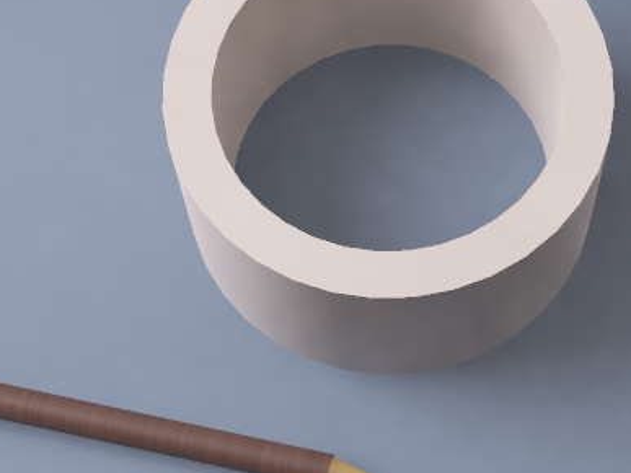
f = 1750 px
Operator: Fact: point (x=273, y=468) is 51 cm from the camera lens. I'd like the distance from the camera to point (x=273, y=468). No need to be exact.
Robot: 51 cm.
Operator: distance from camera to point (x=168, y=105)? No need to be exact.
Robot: 50 cm.
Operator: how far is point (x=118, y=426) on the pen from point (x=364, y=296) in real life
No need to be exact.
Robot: 9 cm.
